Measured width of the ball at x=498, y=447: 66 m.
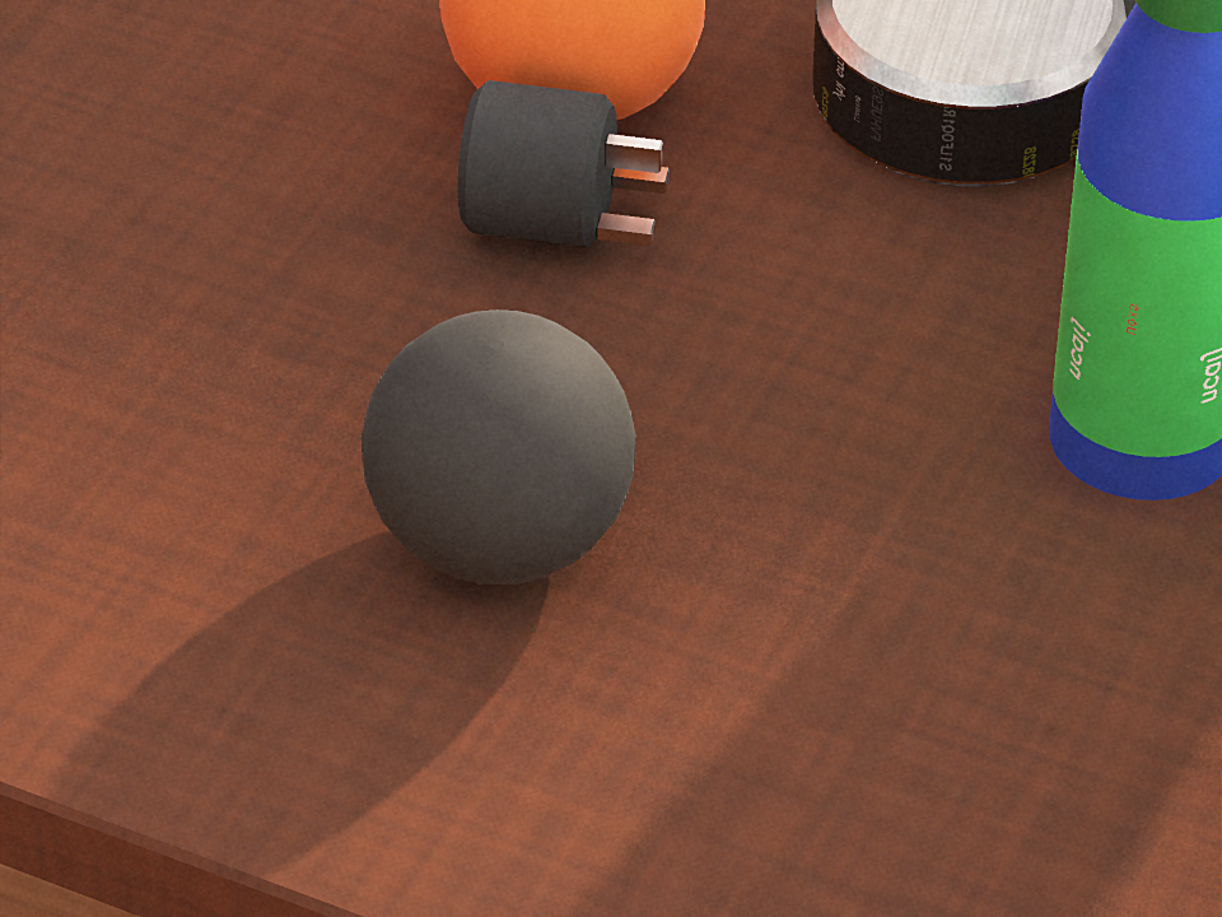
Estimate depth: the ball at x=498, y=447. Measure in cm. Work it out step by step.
66 m can't be right, so I'll go by the picture.
Real size ≈ 6.6 cm
Edge pixels: (401, 350), (595, 544)
Apparent size = sqrt((595 - 401)^2 + (544 - 350)^2) = 274 px
Focal length ≈ 4220 px
Depth = focal length * real size / apparent size = 4220 * 6.6 / 274 = 101.6 cm
